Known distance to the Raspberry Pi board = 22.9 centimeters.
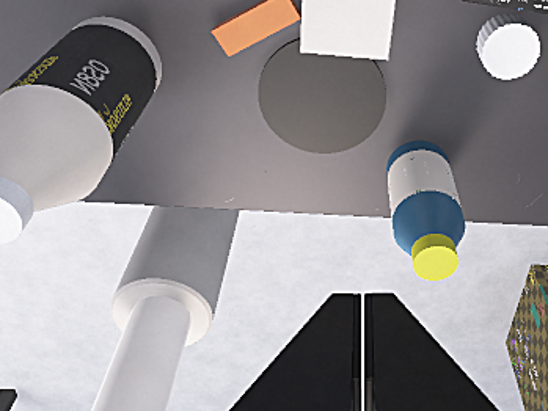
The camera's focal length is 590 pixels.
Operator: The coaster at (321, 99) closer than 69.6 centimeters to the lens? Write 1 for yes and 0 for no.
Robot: 1
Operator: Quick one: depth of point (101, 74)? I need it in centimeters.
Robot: Close to 36.9 centimeters.
